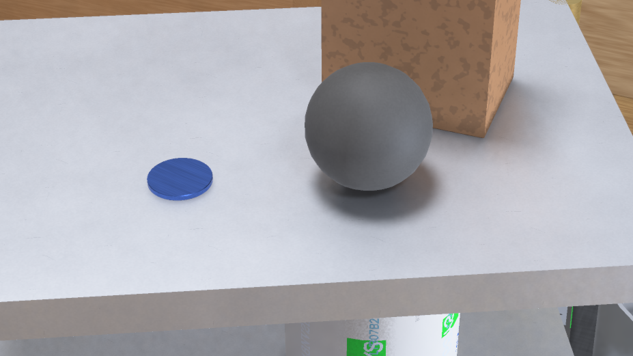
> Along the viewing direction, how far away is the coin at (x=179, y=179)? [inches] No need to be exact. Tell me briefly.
Around 17 inches.
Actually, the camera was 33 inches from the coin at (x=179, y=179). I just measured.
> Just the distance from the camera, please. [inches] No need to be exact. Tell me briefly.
That's given as 33 inches.
